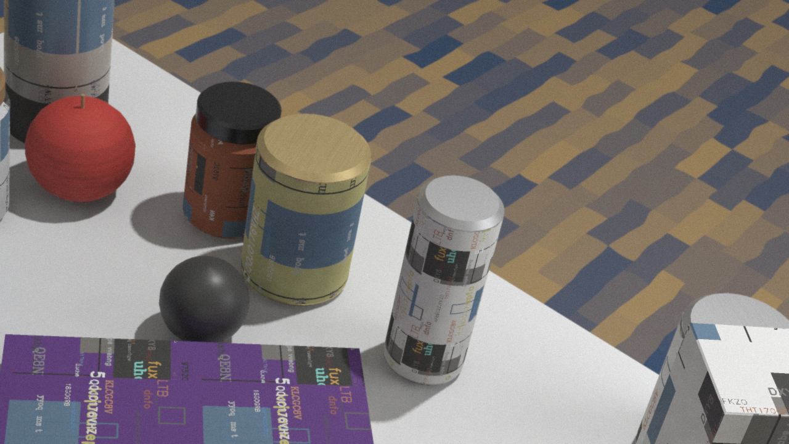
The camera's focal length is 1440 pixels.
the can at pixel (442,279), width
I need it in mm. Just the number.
52
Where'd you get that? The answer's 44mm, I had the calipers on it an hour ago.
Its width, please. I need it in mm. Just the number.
44
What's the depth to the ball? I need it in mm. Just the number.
750
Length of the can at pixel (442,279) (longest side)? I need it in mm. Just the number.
118
